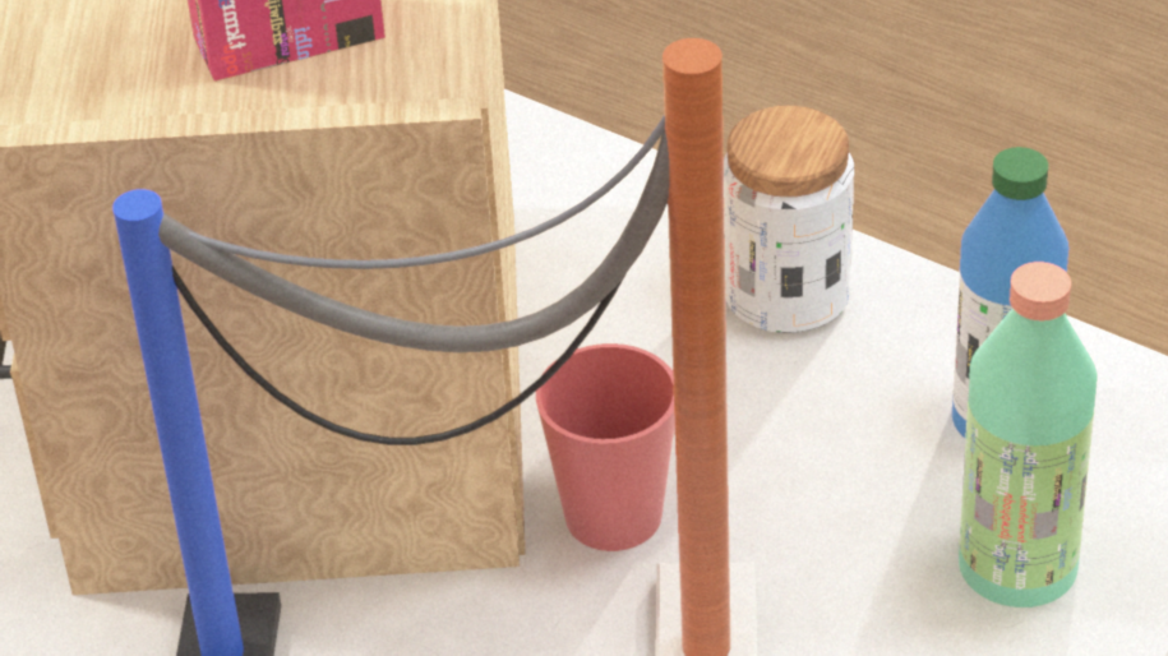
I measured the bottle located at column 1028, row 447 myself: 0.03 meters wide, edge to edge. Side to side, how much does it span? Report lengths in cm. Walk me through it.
Real span ≈ 3.0 cm (from the question)
No estimate is needed, so the answer is 3.0 cm.
